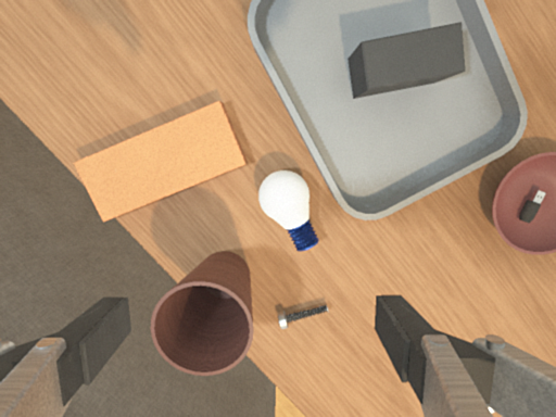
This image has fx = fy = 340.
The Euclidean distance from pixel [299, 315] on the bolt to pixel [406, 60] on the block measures 27 cm.
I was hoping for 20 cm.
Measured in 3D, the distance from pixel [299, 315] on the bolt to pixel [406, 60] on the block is 27 cm.
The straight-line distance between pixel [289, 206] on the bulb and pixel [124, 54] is 22 cm.
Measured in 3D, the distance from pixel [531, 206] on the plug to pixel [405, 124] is 15 cm.
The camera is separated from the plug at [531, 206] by 34 cm.
